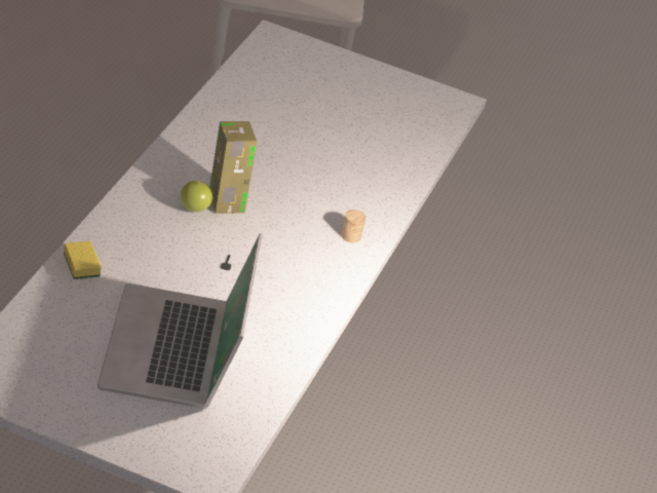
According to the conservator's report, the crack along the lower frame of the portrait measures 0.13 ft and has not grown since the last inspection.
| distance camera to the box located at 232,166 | 13 ft |
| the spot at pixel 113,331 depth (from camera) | 12 ft |
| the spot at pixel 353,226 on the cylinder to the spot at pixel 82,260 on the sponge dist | 2 ft |
